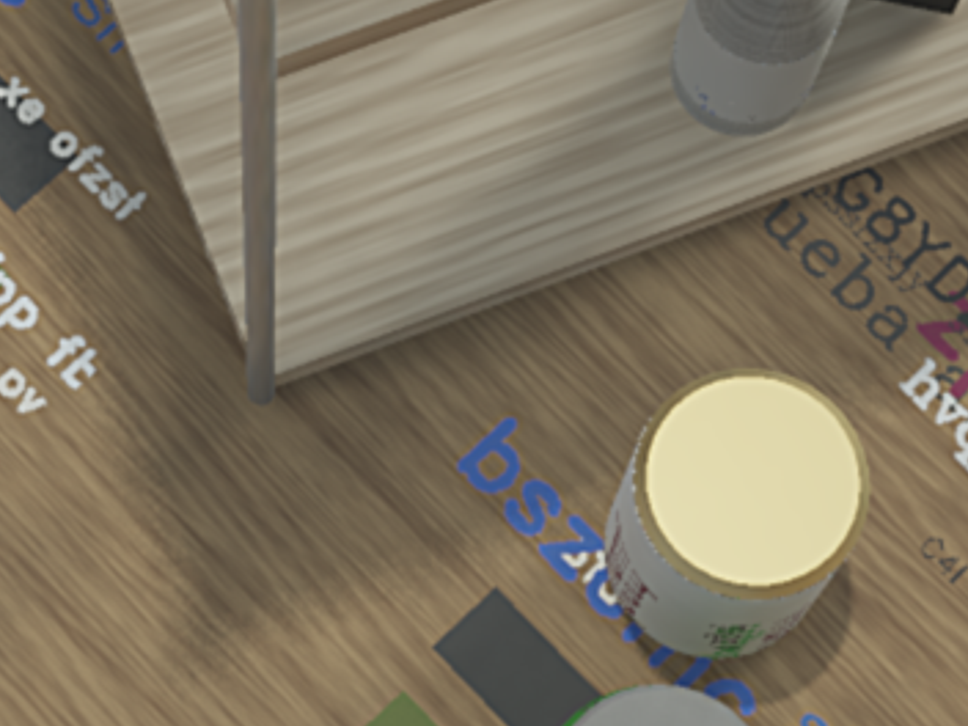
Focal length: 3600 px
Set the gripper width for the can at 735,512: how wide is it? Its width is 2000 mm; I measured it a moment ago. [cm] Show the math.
2000 mm can't be right, so I'll go by the picture.
Depth ≈ 111.7 cm
Edge pixels: (631, 462), (838, 566)
Span in pixels = √((838 − 631)² + (566 − 462)²) = 232 px
True span = depth × span in pixels ÷ focal length = 111.7 × 232 ÷ 3600 = 7.2 cm
